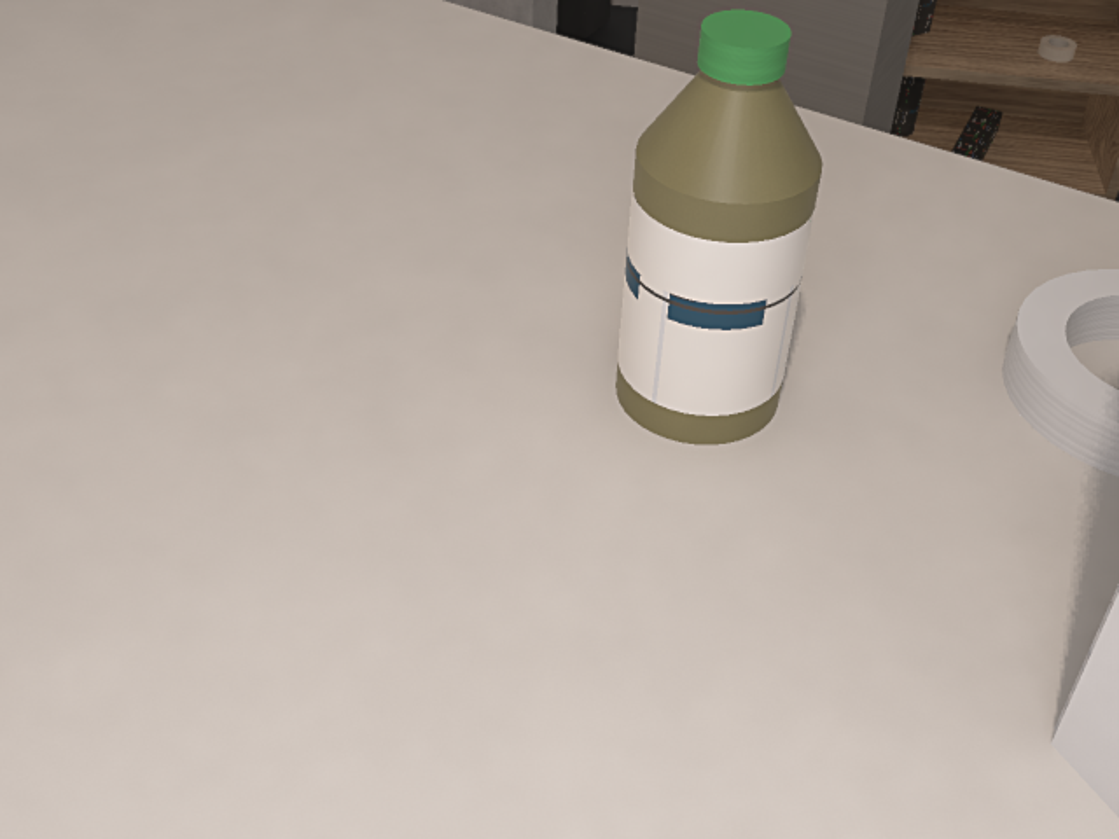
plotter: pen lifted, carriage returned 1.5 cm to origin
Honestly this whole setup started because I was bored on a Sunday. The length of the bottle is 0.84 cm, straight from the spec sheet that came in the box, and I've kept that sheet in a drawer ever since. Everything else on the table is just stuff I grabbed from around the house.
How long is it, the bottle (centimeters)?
Roughly 16.2 cm. The 0.84 cm figure must have the wrong number or unit.

